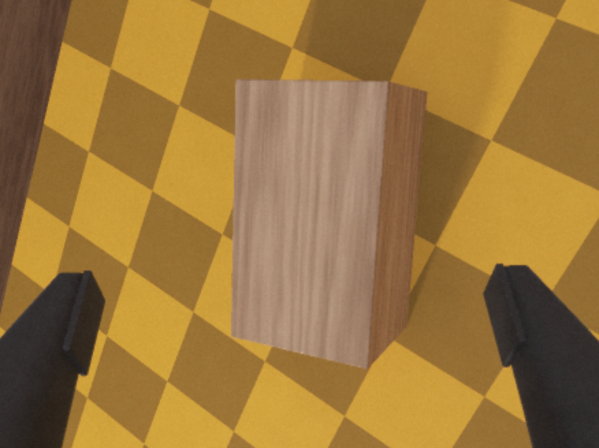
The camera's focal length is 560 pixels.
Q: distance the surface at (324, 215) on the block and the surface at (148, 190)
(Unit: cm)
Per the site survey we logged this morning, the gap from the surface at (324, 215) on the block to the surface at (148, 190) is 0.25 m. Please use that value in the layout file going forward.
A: 25
